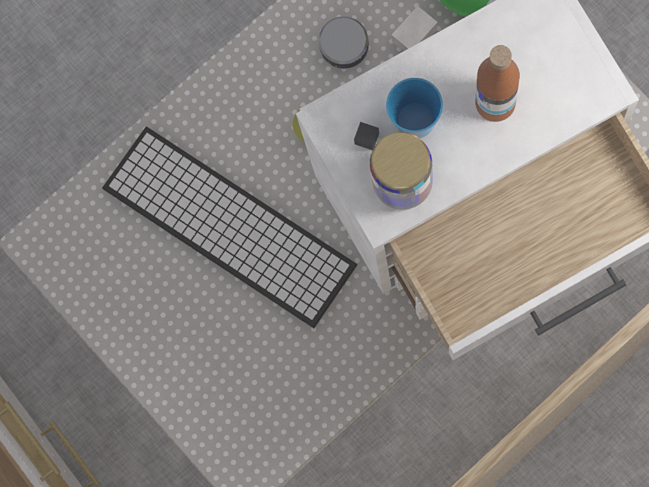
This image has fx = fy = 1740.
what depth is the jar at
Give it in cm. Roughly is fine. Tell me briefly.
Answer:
Looks like 241 cm.
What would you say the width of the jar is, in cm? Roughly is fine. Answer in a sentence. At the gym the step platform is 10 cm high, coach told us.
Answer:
My estimate is 9 cm.
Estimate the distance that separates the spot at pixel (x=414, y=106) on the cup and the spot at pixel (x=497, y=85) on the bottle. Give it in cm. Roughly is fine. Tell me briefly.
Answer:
Just about 20 cm.
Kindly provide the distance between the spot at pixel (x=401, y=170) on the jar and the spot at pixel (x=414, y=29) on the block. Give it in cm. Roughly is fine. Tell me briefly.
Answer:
Roughly 61 cm.
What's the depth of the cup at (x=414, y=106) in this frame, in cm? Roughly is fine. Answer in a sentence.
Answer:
Its depth is about 256 cm.
